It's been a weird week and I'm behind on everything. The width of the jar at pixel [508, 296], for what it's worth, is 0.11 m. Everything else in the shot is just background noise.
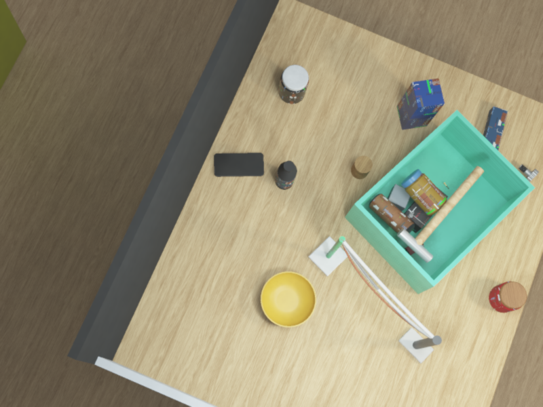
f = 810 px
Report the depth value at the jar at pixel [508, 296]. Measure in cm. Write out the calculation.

True size ~ 11.0 cm, as given
Endpoints: (489, 303), (525, 291)
Apparent size = sqrt((525 - 489)**2 + (303 - 291)**2) = 38 px
Distance from the camera = focal length * true size / apparent size = 810 * 11.0 / 38 = 234.5 cm
